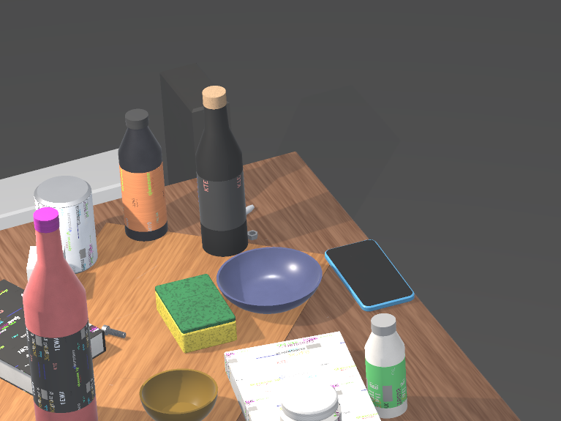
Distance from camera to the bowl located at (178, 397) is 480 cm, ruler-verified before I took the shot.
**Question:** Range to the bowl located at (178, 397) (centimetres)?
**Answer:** 480 cm

